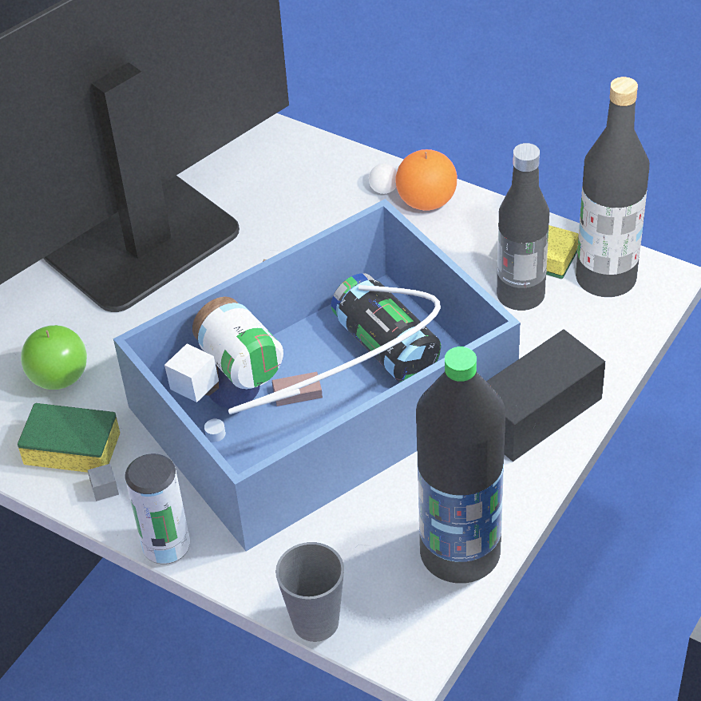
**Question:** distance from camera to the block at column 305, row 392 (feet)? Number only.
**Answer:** 6.3

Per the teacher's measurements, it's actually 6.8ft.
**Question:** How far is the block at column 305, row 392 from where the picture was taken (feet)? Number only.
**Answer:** 6.8

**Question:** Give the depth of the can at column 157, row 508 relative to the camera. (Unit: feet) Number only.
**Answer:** 6.1

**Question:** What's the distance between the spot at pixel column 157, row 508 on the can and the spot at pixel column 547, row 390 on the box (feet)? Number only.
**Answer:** 1.6

